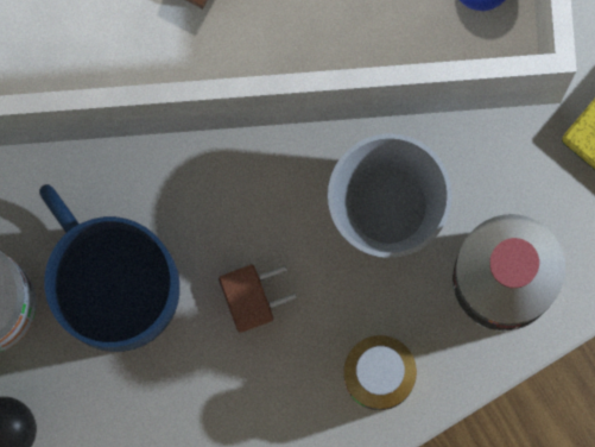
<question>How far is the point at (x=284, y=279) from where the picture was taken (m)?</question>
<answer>Relative to the camera, the point at (x=284, y=279) sits at a depth of 3.02 meters.</answer>
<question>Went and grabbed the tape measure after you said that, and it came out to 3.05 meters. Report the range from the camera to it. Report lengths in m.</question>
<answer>The range from the camera to the point at (x=284, y=279) is 3.05 meters.</answer>
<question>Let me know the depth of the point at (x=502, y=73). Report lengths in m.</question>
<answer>The point at (x=502, y=73) sits 2.83 meters from the camera.</answer>
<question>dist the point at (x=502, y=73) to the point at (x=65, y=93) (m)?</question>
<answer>Taking depth into account, the point at (x=502, y=73) and the point at (x=65, y=93) are 0.27 meters apart.</answer>
